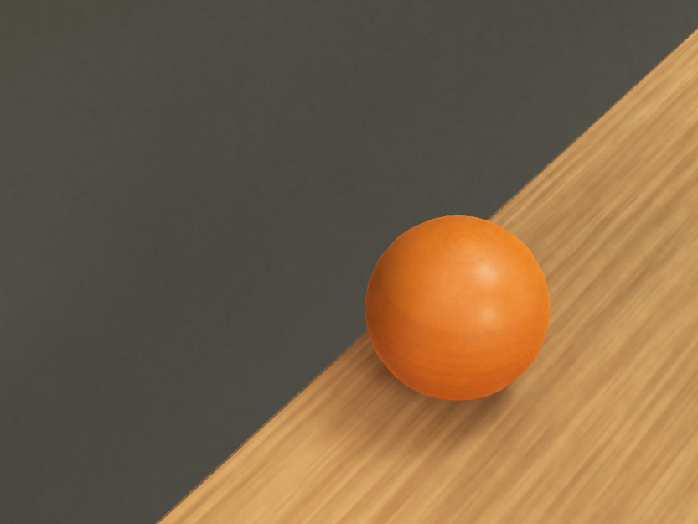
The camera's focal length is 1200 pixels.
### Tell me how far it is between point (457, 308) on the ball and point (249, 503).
Around 0.099 m.

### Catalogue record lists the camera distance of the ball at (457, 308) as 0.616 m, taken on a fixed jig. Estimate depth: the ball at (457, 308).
0.616 m.

